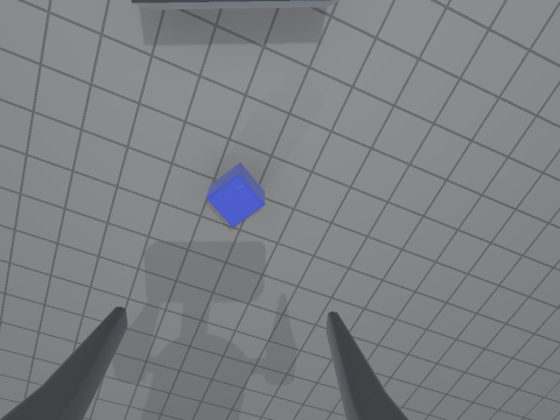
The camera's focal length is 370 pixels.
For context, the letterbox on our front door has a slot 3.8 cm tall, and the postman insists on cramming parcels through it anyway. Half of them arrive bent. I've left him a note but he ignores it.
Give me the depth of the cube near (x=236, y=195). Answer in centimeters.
around 21 cm
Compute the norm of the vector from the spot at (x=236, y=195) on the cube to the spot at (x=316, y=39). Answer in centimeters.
around 9.6 cm
